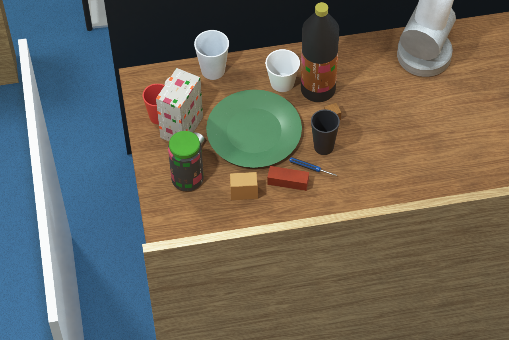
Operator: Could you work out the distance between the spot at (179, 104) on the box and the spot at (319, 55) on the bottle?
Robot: 0.35 metres.
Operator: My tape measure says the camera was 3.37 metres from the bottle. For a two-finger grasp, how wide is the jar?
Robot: 0.08 metres.
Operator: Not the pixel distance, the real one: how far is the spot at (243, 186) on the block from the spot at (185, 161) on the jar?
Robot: 0.15 metres.
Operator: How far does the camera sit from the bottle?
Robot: 3.37 metres.
